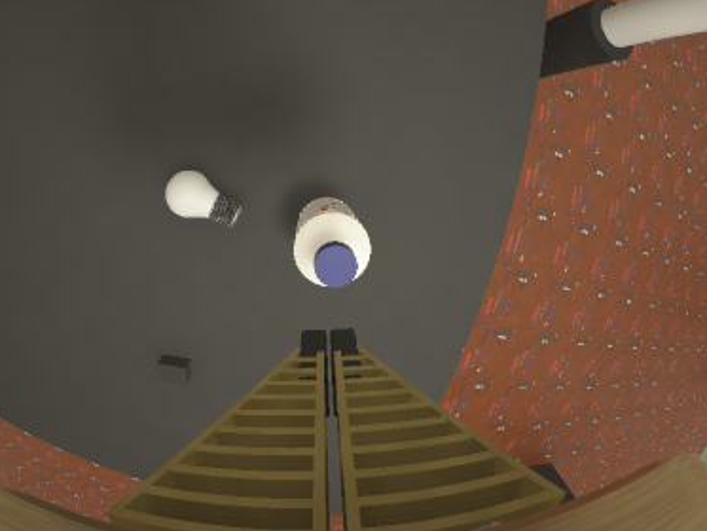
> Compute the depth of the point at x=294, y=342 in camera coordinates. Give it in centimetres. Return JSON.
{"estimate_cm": 41}
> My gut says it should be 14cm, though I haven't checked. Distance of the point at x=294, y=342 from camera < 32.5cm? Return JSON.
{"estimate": false}
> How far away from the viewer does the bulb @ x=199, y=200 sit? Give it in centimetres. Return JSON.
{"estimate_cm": 30.8}
